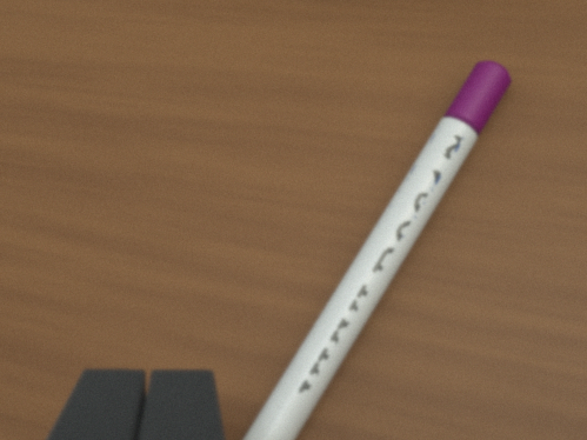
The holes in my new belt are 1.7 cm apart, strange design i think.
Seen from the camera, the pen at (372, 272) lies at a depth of 15.1 cm.
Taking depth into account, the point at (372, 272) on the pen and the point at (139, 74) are 7.5 cm apart.
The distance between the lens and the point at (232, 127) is 17.9 cm.
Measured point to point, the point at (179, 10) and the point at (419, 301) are 8.9 cm apart.
